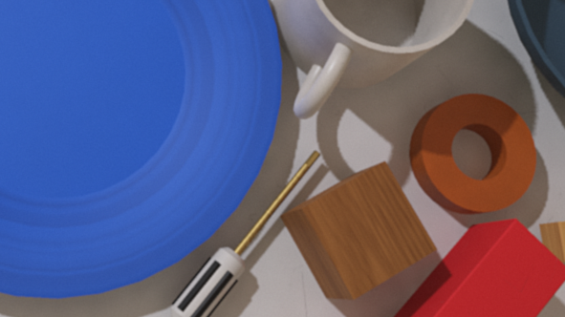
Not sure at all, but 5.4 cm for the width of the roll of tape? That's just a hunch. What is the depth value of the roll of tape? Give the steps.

Physical size ≈ 7.0 cm
Edge pixels: (417, 183), (528, 128)
Apparent size = sqrt((528 - 417)^2 + (183 - 128)^2) = 124 px
Focal length ≈ 870 px
Distance from the camera = focal length * physical size / apparent size = 870 * 7.0 / 124 = 49.1 cm
